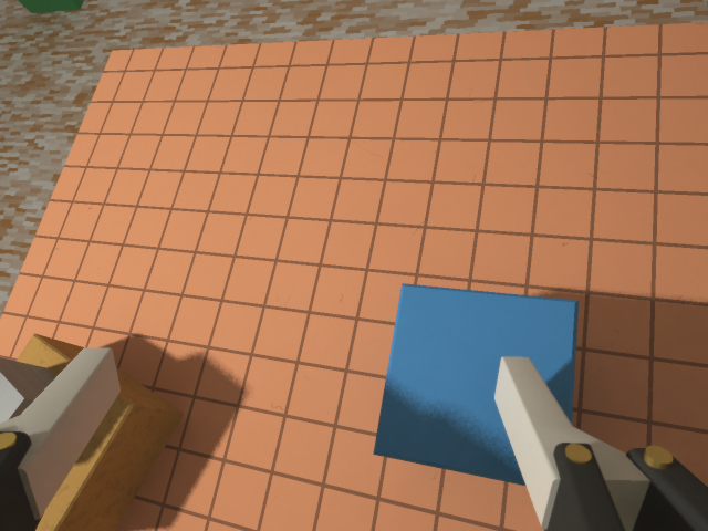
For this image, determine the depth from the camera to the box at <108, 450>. 192mm
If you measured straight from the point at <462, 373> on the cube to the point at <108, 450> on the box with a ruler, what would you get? 133mm
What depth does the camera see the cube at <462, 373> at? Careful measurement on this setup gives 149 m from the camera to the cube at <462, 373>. I think there's been a mix-up: it looks like 149mm, not 149 m.
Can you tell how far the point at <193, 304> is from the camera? 243mm
